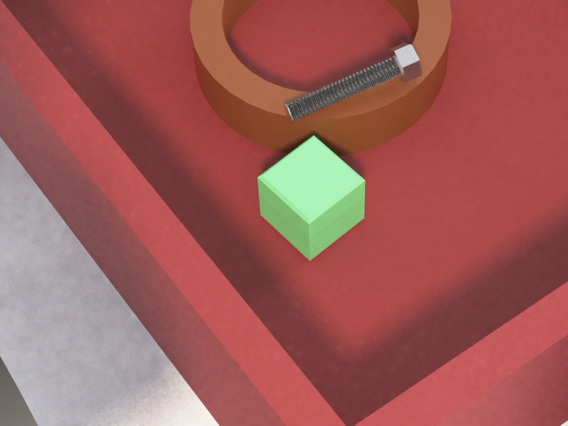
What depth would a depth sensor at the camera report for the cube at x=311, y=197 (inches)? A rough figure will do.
Around 21 inches.
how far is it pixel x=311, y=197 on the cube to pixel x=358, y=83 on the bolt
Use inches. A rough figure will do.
Around 2 inches.
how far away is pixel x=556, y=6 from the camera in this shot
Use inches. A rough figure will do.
Around 24 inches.
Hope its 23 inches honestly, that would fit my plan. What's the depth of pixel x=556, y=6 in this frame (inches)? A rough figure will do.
Around 24 inches.
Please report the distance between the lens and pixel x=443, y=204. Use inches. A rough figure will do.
Around 22 inches.
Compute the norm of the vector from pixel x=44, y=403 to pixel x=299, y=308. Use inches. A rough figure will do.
Around 4 inches.
